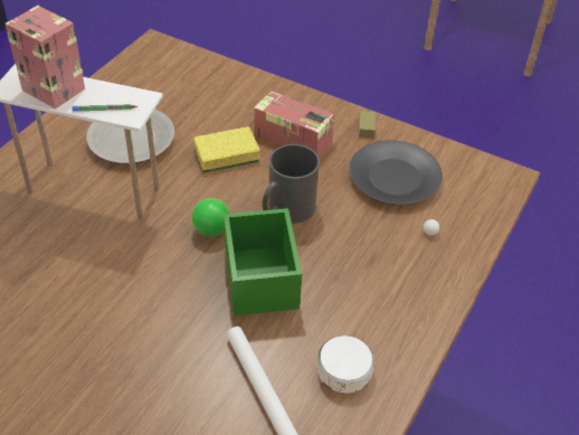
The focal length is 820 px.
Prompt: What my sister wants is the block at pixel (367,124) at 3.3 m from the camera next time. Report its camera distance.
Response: 1.6 m

